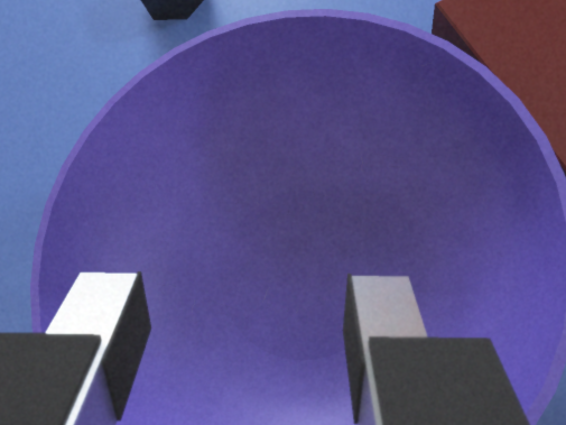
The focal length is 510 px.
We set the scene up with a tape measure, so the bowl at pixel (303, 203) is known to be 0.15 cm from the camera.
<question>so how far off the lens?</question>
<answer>It looks closer to 20.6 cm, so I'd double-check that 0.15 cm.</answer>
